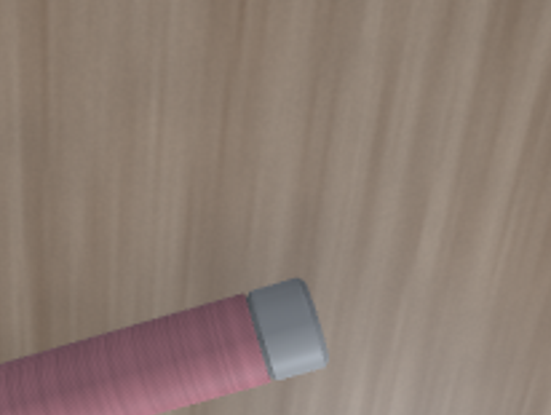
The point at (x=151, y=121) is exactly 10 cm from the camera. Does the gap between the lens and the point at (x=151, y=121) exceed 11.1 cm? no
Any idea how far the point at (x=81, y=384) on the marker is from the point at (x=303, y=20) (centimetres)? 5.2 cm
